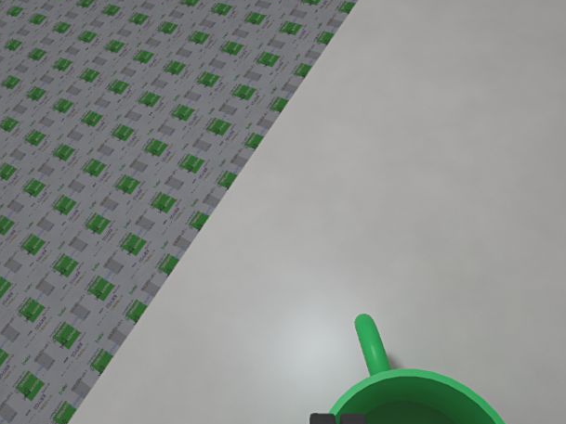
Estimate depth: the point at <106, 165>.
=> approx. 1.653 m
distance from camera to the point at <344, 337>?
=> approx. 0.309 m
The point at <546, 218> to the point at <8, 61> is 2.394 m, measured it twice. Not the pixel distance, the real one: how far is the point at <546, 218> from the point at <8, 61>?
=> 2.394 m
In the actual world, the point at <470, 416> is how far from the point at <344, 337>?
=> approx. 0.107 m
